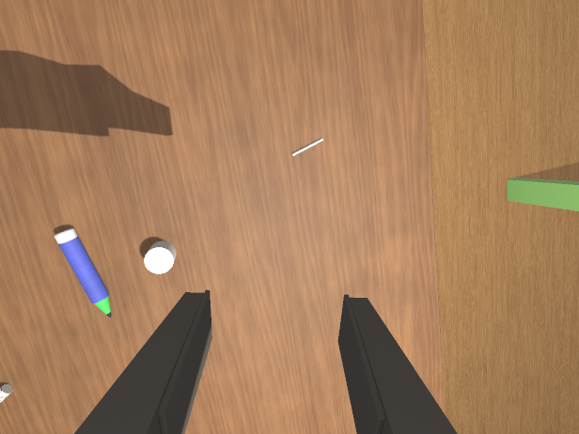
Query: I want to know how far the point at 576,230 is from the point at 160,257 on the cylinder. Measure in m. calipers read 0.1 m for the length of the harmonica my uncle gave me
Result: 1.915 m
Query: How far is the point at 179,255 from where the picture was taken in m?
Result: 0.319 m
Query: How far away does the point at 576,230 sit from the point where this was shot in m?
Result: 1.522 m
